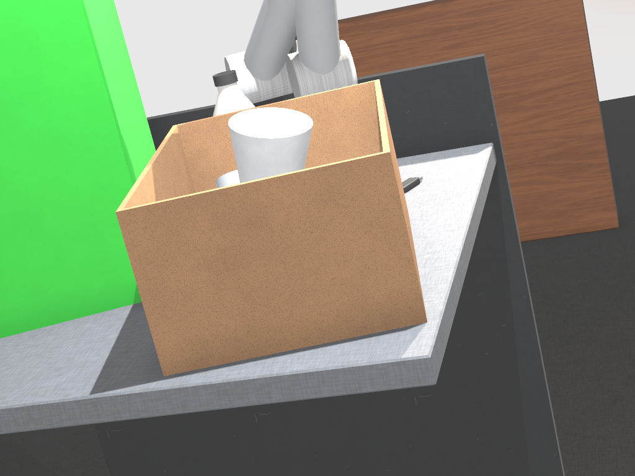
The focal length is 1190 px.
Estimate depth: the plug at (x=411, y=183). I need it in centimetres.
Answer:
About 157.2 cm
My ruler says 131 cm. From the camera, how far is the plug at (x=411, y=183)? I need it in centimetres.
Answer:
131 cm
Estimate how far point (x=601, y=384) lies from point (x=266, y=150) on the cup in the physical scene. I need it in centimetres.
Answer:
About 153.5 cm
